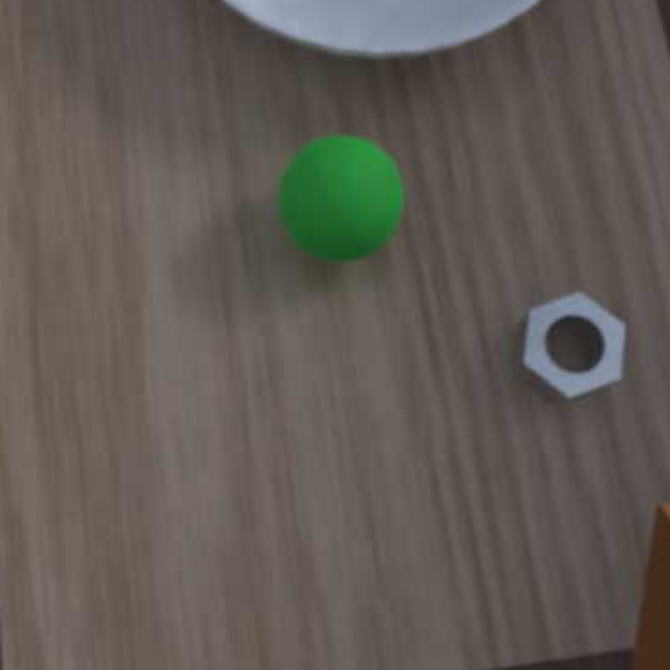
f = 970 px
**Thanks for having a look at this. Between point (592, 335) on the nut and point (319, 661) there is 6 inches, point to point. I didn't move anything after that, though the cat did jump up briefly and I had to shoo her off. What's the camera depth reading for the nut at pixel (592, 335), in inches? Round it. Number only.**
14

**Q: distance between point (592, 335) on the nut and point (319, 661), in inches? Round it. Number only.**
6

